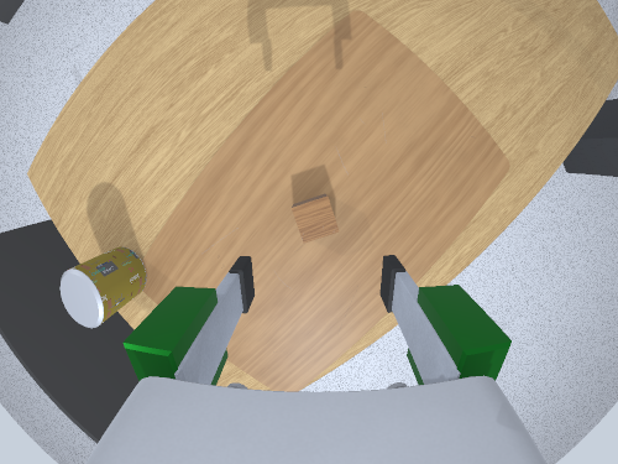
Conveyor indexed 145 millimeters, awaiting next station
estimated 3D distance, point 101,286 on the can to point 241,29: 349 millimeters
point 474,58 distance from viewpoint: 291 millimeters
